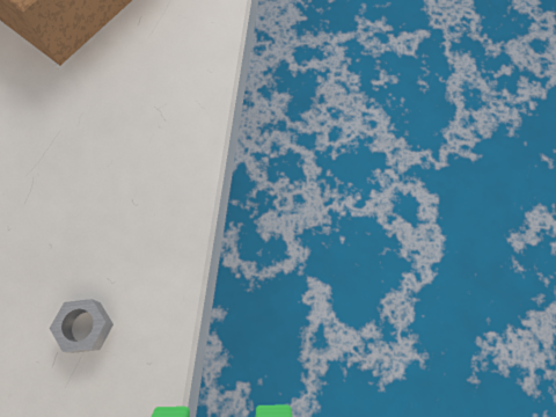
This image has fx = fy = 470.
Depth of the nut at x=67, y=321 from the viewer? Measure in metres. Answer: Depth: 0.188 m.
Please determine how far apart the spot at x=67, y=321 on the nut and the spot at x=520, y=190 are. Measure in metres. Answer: It's about 1.026 m.
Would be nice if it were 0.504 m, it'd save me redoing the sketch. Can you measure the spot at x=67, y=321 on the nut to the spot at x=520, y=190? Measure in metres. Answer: Straight line: 1.026 m.
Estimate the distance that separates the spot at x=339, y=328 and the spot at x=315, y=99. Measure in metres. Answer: 0.513 m or so.
